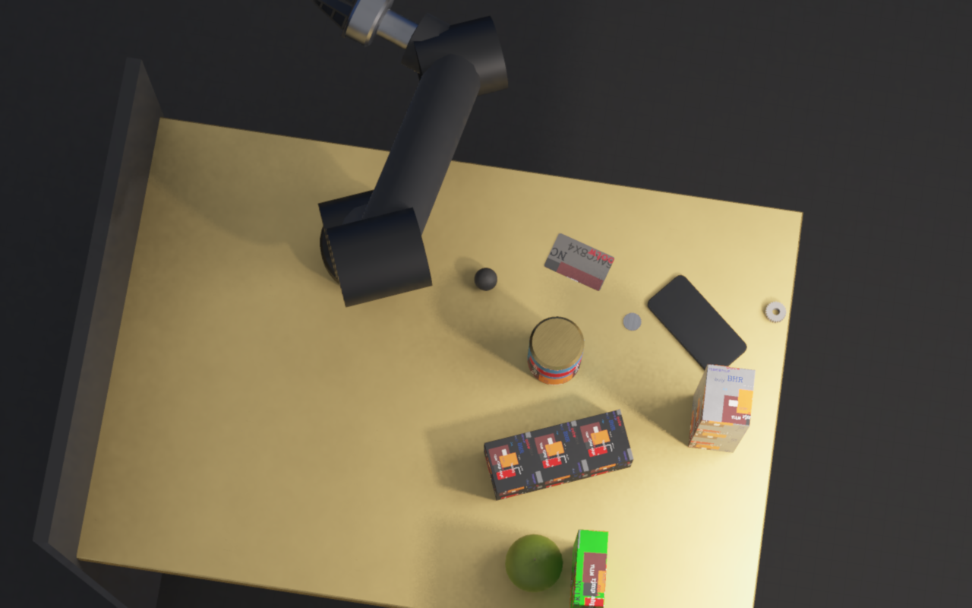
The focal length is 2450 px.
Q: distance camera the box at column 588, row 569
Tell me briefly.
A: Somewhere near 10.4 ft.
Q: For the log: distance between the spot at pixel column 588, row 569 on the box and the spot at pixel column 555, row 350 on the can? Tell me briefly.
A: 1 ft
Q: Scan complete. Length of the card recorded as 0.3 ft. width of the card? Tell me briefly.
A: 0.2 ft wide.
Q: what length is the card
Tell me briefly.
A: 0.3 ft.
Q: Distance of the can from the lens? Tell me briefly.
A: The camera is 11.6 ft from the can.
